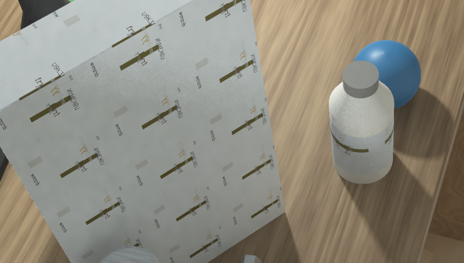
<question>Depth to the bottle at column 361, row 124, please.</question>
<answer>74.9 cm</answer>
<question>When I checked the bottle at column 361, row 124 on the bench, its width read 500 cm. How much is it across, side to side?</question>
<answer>It looks closer to 5.4 cm, so I'd double-check that 500 cm.</answer>
